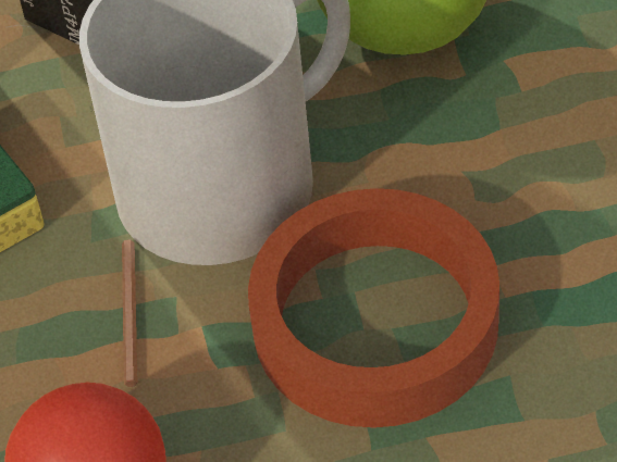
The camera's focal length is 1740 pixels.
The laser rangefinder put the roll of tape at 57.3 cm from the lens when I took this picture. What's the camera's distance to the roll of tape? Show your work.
Depth = 57.3 cm (from the question)
There's nothing to calculate: the depth is 57.3 cm.
